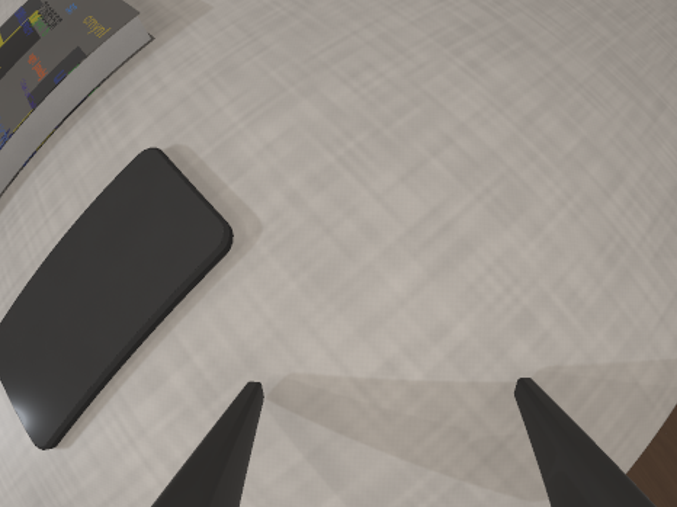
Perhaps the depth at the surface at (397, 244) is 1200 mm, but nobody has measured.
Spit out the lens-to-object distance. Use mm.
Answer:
About 149 mm.
